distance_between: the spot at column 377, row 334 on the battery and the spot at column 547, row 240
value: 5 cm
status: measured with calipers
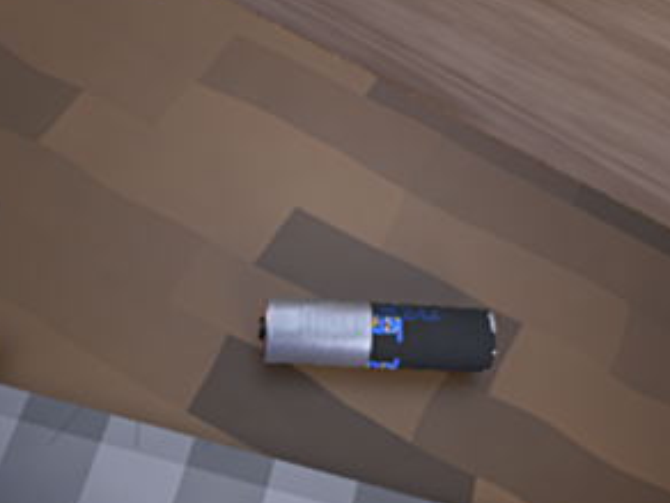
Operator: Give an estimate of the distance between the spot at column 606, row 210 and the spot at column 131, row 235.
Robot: around 10 cm
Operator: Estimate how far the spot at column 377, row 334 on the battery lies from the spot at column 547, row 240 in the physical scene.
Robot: 5 cm
